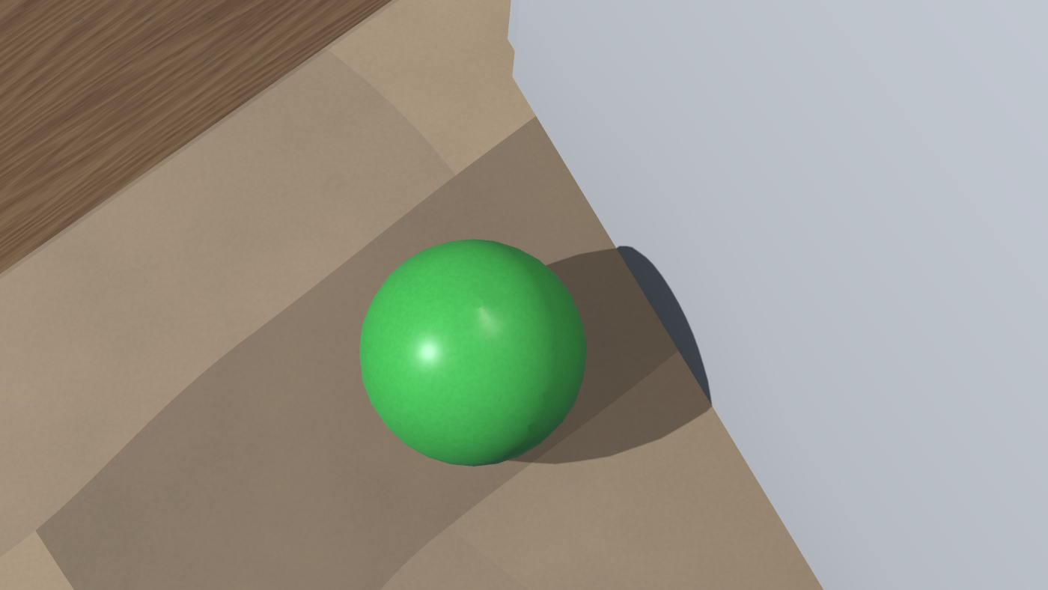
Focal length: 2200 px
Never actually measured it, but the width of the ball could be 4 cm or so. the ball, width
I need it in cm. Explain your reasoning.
Distance ≈ 40.7 cm
Endpoints: (360, 341), (585, 363)
Span in pixels = √((585 − 360)² + (363 − 341)²) = 226 px
Physical span = distance × span in pixels ÷ focal length = 40.7 × 226 ÷ 2200 = 4.2 cm
